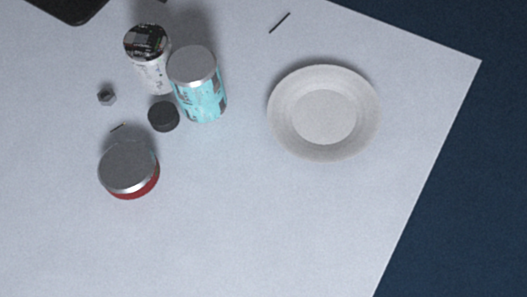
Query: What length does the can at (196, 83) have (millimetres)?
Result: 123 millimetres
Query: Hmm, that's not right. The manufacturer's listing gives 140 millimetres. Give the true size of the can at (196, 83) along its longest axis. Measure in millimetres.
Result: 140 millimetres
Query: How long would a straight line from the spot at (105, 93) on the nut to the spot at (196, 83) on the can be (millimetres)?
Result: 237 millimetres
